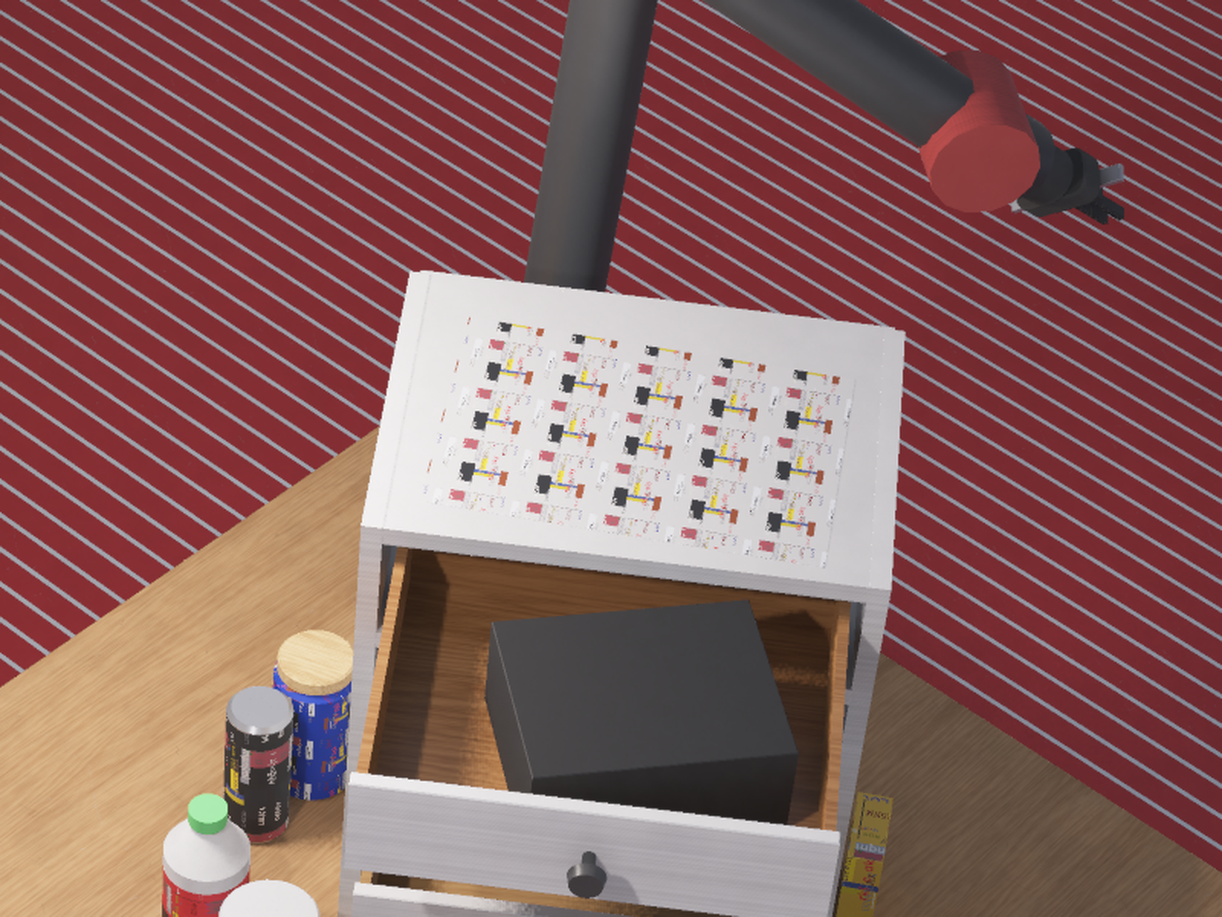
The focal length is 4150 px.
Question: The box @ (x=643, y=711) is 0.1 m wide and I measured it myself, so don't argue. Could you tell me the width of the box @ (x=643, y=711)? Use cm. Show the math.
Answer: Actual size ≈ 10.0 cm (your figure)
So the width is 10.0 cm.
